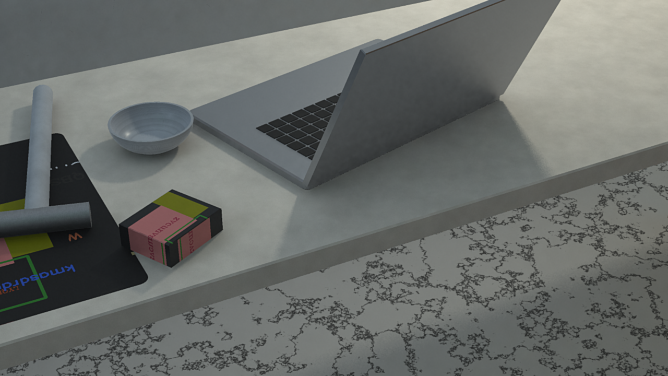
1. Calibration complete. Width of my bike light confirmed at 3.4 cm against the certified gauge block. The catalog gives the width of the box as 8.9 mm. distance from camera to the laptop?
104.4 cm
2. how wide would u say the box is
About 8.9 cm, going by the photo. Is 8.9 mm a typo?
